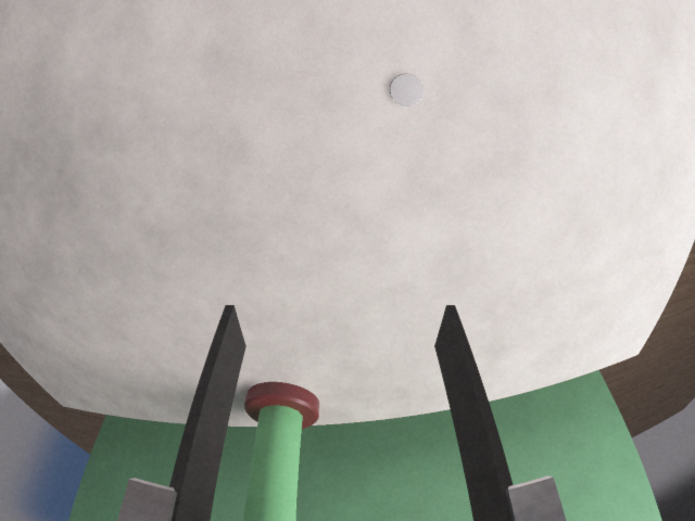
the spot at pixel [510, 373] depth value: 0.343 m.
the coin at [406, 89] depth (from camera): 0.171 m.
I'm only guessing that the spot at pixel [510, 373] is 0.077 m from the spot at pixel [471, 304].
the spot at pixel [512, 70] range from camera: 0.161 m.
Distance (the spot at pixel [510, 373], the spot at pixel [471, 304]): 0.147 m.
